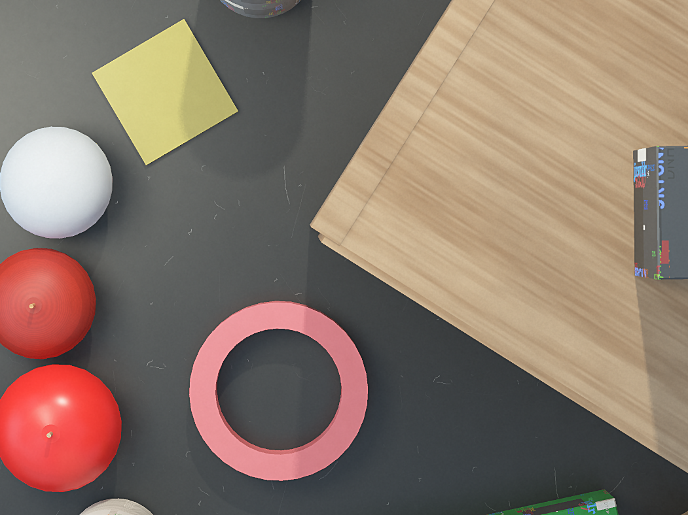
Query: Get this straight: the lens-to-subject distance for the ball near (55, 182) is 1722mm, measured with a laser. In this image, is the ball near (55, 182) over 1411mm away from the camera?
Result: Yes
